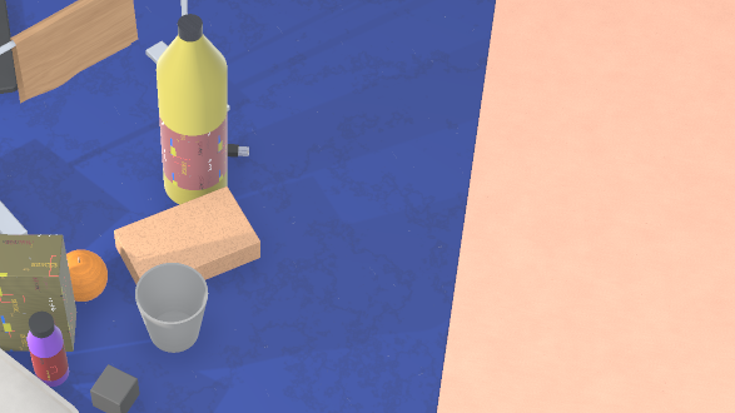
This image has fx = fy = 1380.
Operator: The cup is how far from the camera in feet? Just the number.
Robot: 5.9
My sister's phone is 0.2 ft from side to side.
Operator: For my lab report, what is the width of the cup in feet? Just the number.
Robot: 0.3
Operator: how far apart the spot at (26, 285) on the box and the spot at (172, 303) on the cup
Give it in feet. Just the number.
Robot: 0.7
